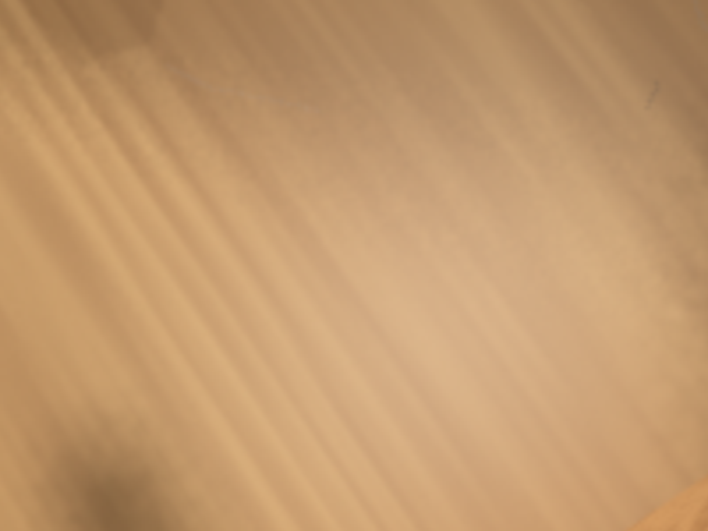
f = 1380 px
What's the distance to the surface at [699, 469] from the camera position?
About 14.7 centimeters from the camera.
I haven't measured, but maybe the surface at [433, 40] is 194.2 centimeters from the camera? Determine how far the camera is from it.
Estimated at 15.5 centimeters.
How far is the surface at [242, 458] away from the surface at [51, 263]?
roughly 3.3 centimeters
